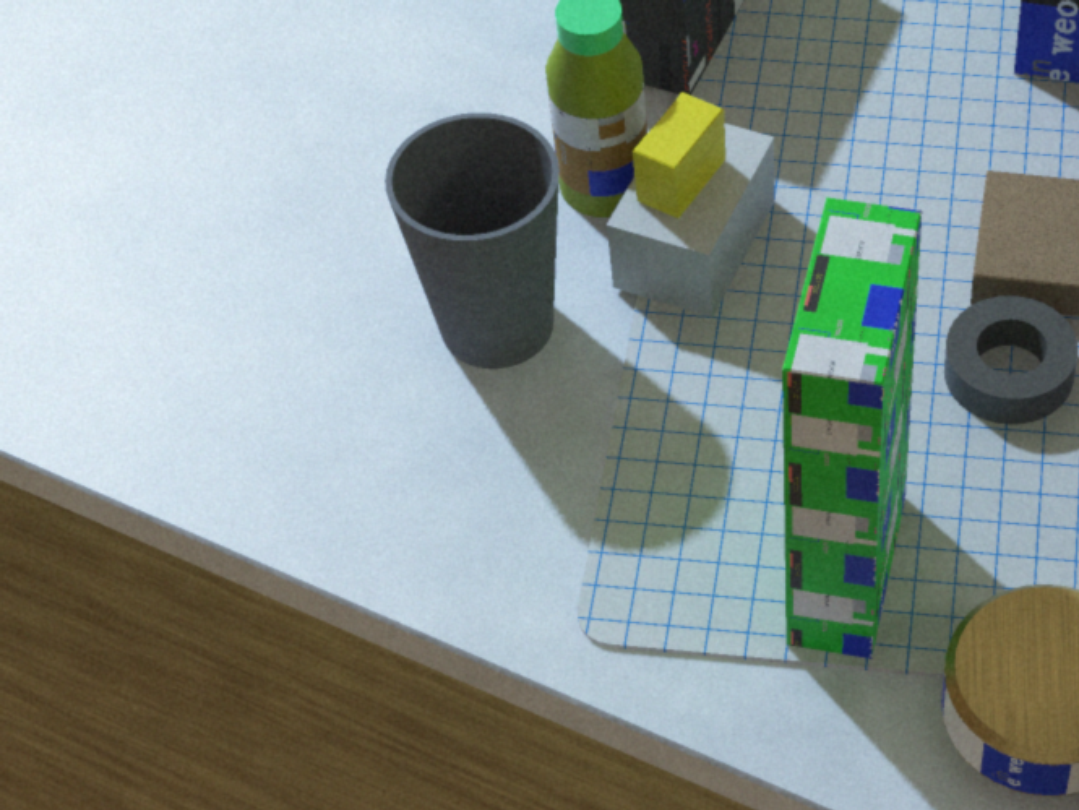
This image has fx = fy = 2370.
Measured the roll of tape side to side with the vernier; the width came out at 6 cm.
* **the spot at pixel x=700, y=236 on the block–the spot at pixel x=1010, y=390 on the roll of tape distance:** 16 cm
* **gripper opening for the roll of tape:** 6 cm
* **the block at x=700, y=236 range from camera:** 111 cm
